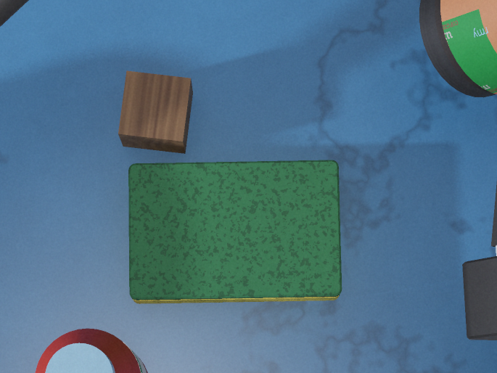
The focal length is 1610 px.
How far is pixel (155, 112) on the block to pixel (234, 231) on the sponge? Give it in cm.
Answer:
roughly 7.2 cm
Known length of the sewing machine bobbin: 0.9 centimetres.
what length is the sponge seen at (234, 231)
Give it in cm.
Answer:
roughly 10.6 cm
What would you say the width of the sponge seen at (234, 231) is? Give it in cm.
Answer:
roughly 7 cm
